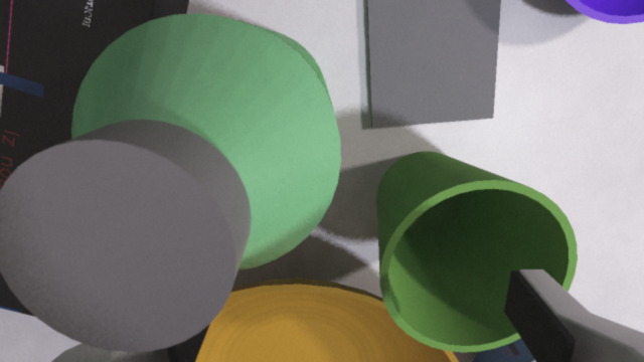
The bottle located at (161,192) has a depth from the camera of 1.9 in.
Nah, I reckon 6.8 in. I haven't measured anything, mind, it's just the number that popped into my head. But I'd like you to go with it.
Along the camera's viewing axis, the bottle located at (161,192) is 1.9 in out.
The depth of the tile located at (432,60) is 7.3 in.
